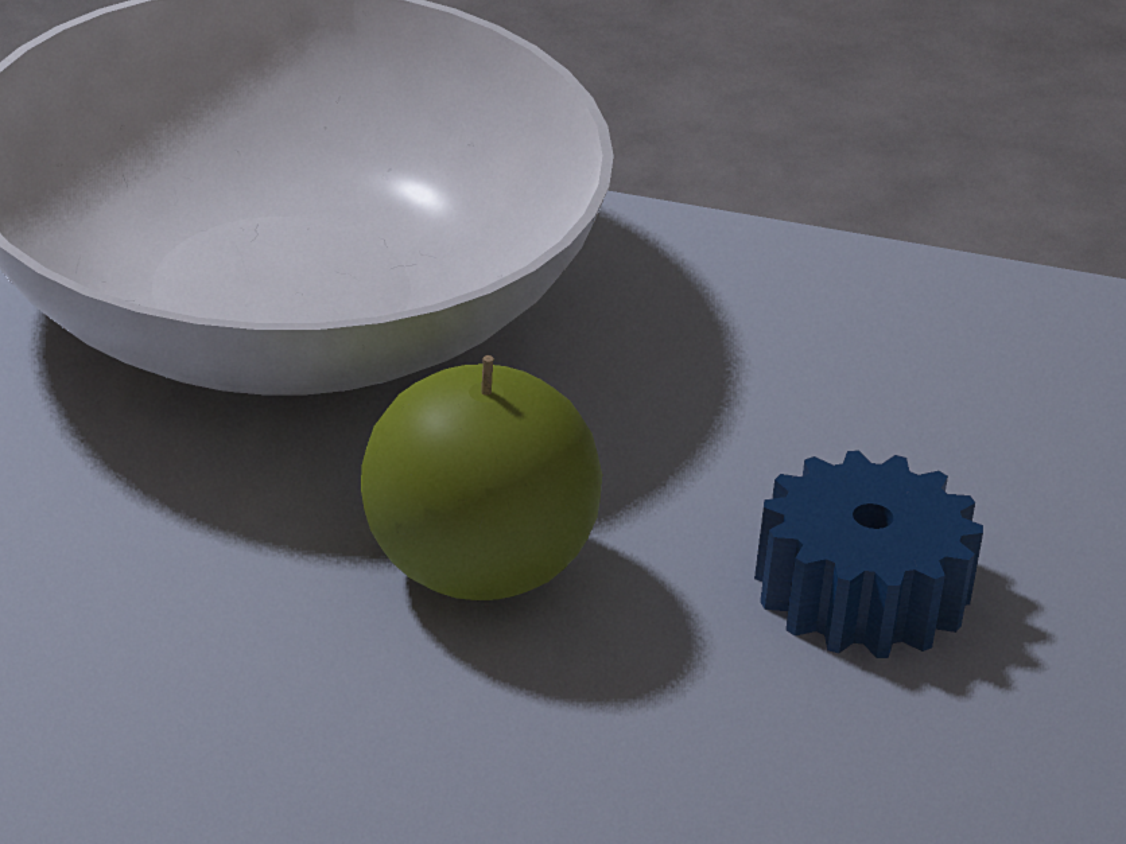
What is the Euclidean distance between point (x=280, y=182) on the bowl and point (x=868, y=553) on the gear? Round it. 24 centimeters
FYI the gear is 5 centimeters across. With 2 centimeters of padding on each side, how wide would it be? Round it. 9 centimeters
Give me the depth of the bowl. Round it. 88 centimeters
